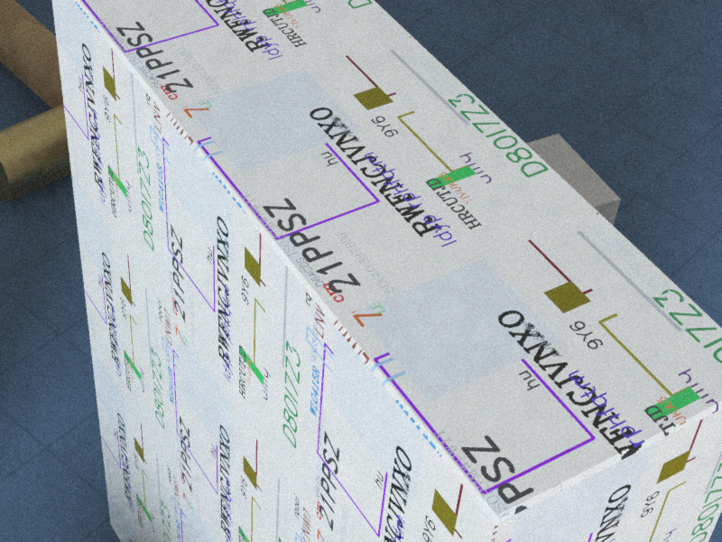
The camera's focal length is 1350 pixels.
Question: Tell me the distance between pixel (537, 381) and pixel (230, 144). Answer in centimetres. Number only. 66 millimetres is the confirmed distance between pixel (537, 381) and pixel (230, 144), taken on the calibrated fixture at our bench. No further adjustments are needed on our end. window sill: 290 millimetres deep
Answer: 6.6

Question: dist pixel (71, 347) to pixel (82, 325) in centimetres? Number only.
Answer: 1

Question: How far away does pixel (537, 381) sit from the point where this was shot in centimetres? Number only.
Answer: 18.7

